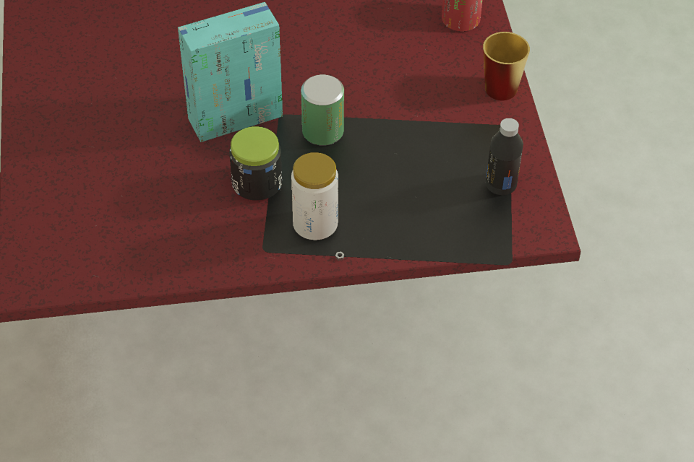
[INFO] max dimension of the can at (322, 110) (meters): 0.12
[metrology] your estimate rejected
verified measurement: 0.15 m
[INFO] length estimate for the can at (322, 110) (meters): 0.15
